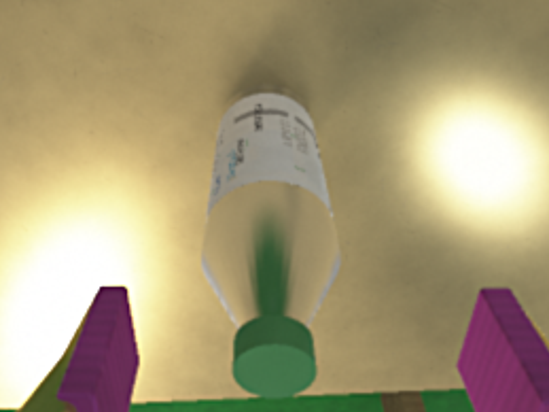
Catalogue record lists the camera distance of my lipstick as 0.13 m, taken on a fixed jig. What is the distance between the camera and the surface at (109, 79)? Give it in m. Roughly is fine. About 0.31 m
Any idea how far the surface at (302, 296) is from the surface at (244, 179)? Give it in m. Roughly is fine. About 0.06 m
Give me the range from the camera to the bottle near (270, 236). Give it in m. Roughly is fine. About 0.2 m
